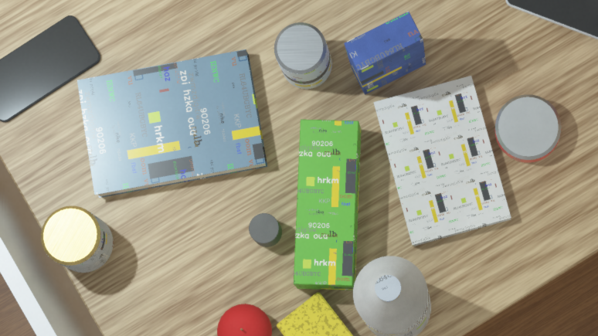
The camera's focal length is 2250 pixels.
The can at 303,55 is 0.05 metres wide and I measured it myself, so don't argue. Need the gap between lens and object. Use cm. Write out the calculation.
Physical size ≈ 5.0 cm (your figure)
Edge pixels: (280, 66), (326, 44)
Apparent size = √((326 - 280)² + (66 - 44)²) = 51 px
Distance = focal length · physical size / apparent size = 2250 · 5.0 / 51 = 220.6 cm
